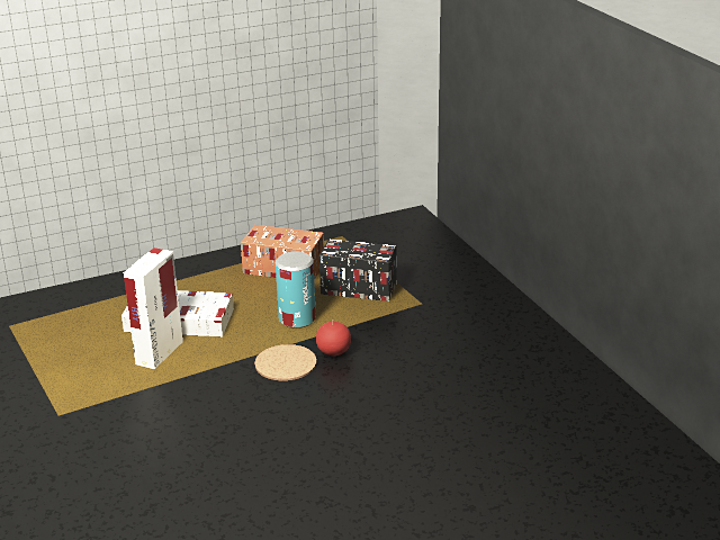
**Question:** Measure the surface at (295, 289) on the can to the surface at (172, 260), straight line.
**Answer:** 22 centimeters or so.

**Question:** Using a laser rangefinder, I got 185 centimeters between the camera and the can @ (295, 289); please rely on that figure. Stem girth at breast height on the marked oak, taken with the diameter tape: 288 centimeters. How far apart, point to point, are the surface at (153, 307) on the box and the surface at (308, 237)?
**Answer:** I get 37 centimeters.

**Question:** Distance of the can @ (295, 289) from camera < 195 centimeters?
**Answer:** Yes

